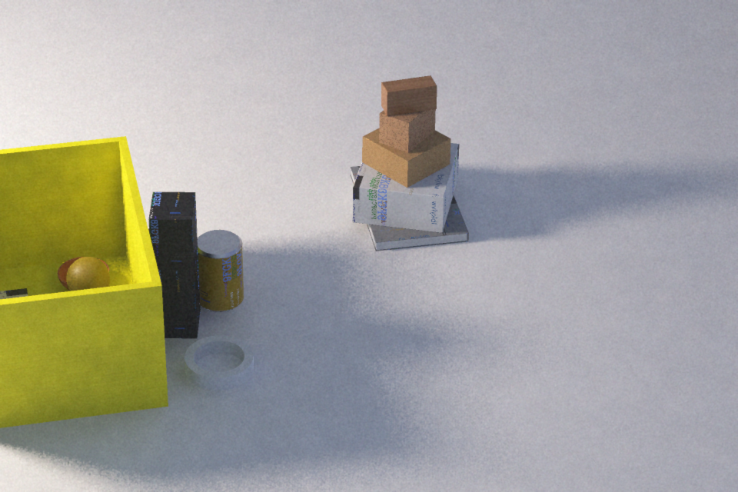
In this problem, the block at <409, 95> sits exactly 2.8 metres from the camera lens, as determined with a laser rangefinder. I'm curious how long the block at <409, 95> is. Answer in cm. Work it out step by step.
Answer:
Distance from the camera ≈ 280.0 cm (as stated)
Edge pixels: (381, 99), (436, 91)
Size in pixels = √((436 - 381)² + (99 - 91)²) = 56 px
Focal length ≈ 2230 px
Physical size = distance from the camera · size in pixels / focal length = 280.0 · 56 / 2230 = 7.0 cm
